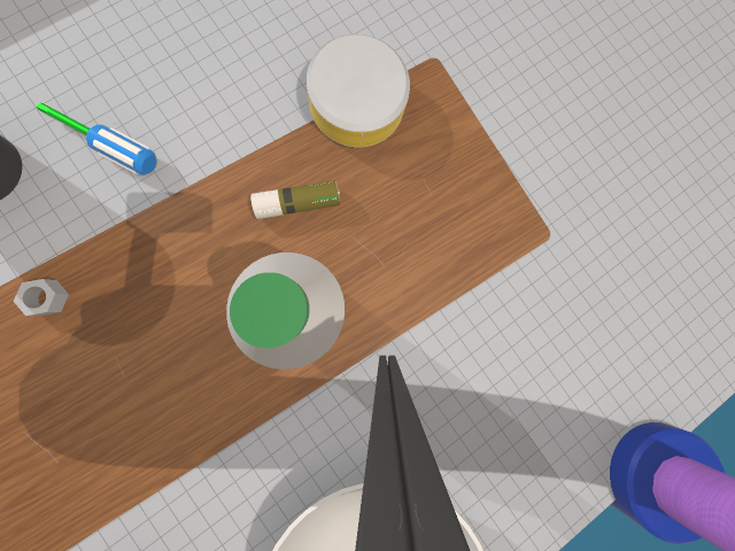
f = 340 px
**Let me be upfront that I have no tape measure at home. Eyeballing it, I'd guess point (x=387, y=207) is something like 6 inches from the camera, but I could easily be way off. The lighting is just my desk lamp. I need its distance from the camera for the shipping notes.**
The camera sees point (x=387, y=207) at a depth of 11.9 inches.

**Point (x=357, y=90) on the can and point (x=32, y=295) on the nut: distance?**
The vector from point (x=357, y=90) on the can to point (x=32, y=295) on the nut has a length of 11.9 inches.

